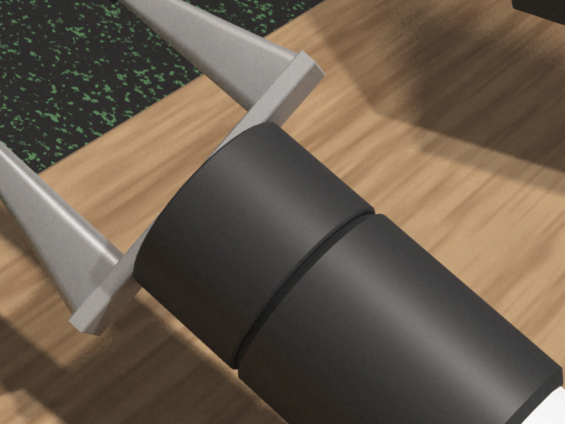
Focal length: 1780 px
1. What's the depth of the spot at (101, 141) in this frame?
67.2cm
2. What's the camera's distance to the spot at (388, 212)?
70.3cm
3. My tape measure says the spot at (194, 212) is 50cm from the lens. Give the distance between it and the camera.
50cm
